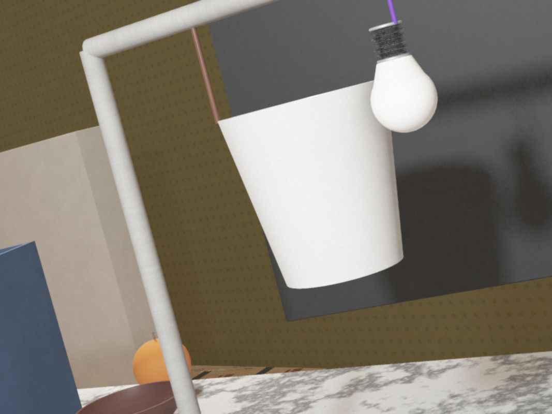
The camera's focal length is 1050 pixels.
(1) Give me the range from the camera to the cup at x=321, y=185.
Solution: 0.513 metres
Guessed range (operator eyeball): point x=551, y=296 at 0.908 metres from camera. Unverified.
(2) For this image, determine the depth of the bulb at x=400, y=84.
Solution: 0.488 metres
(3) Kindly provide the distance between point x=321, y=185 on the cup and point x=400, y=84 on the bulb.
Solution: 0.064 metres
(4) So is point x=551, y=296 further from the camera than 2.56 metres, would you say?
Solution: Yes
